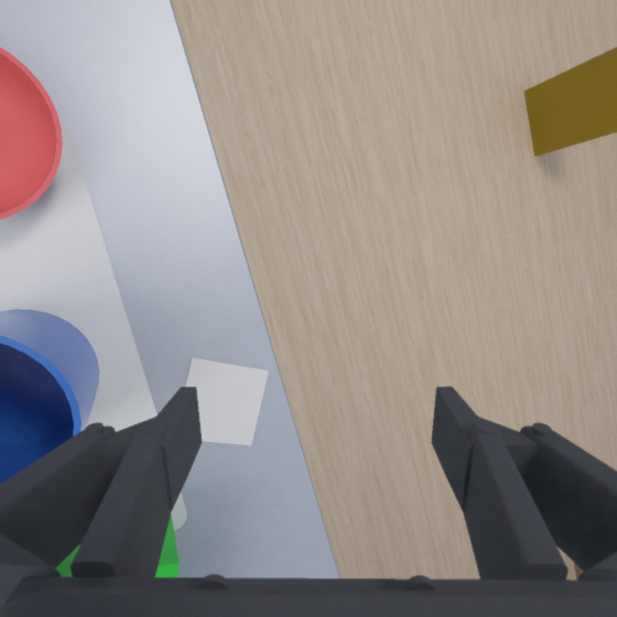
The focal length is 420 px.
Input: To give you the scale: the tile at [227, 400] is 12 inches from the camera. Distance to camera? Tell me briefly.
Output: The tile at [227, 400] sits 12 inches from the camera.
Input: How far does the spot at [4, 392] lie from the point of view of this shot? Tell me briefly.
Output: In camera coordinates, the spot at [4, 392] has a depth of 9.8 inches.
